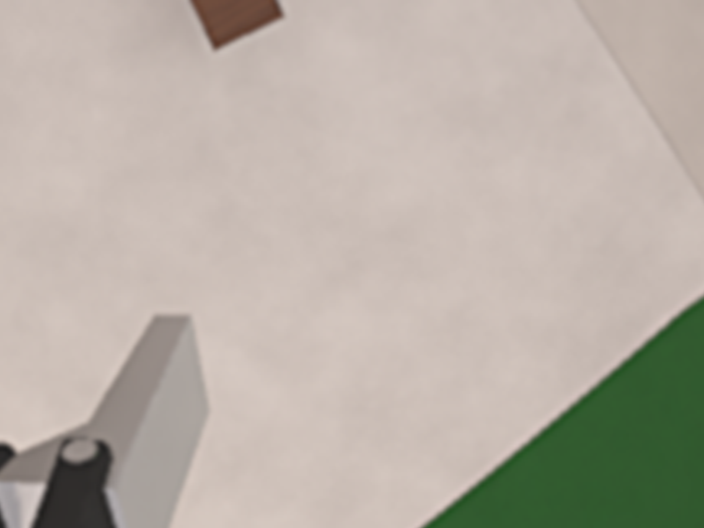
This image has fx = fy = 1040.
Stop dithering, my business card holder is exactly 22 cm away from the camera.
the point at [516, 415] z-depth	55.8 cm
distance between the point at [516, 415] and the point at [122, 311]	21.8 cm
